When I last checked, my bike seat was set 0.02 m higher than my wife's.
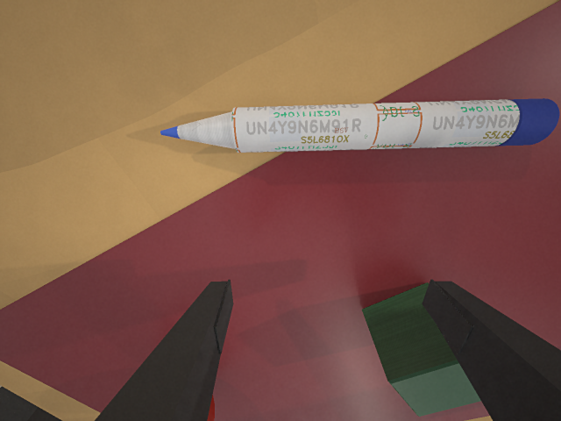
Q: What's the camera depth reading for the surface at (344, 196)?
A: Roughly 0.111 m.
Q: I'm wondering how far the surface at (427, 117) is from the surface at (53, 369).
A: Roughly 0.31 m.
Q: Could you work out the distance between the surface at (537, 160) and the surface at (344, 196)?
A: Roughly 0.087 m.
